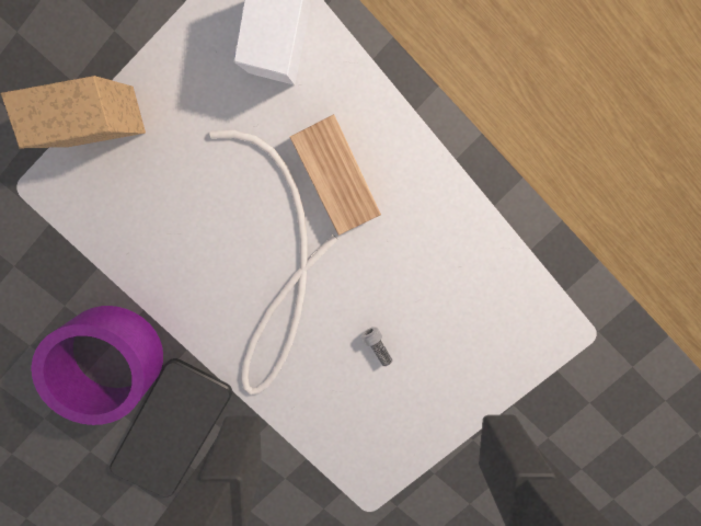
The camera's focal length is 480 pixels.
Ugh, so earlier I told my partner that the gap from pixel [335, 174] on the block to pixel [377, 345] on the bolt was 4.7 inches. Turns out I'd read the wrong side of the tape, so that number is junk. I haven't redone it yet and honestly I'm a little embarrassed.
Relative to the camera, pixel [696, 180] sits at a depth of 50 inches.
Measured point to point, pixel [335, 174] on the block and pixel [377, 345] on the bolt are 6.5 inches apart.
